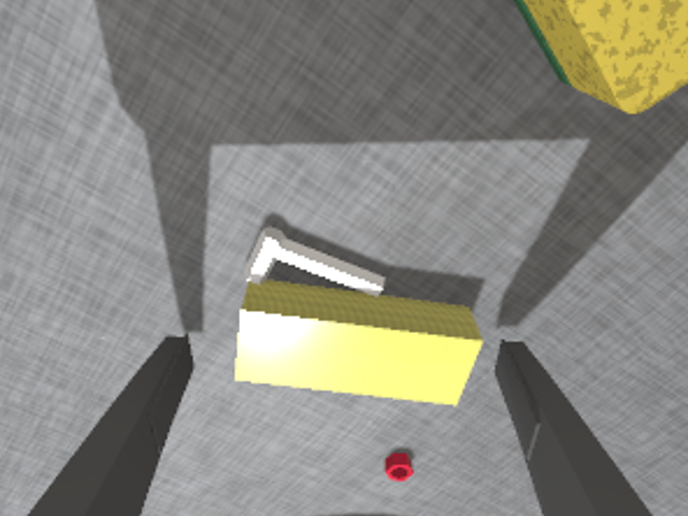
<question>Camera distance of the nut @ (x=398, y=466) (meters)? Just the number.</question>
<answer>0.182</answer>
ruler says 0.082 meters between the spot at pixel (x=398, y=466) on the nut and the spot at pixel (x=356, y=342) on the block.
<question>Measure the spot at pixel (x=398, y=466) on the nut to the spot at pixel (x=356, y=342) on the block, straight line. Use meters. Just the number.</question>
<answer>0.082</answer>
